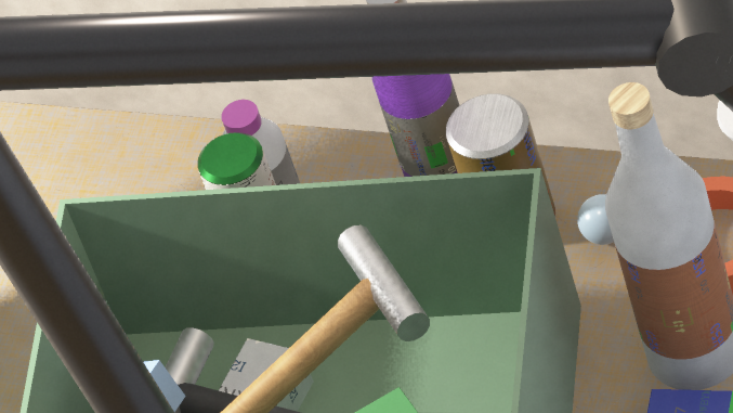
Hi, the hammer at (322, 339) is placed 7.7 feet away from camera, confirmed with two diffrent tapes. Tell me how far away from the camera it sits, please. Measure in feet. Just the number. 7.7
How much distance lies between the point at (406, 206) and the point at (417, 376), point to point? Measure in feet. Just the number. 0.4
